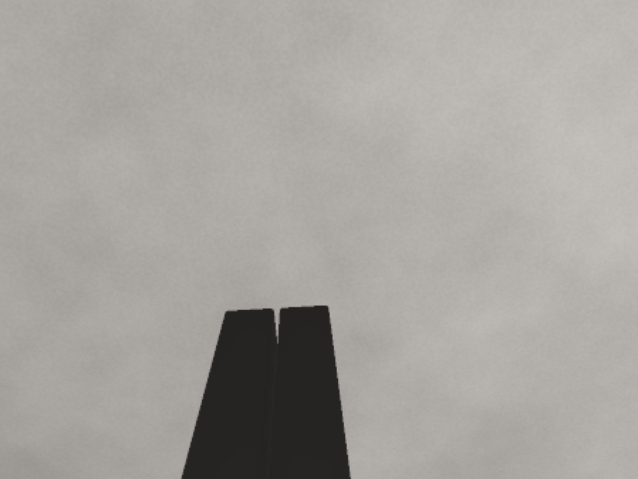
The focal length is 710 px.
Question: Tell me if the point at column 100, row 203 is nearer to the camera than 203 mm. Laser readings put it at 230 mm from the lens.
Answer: No

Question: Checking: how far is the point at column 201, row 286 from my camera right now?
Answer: Around 248 mm

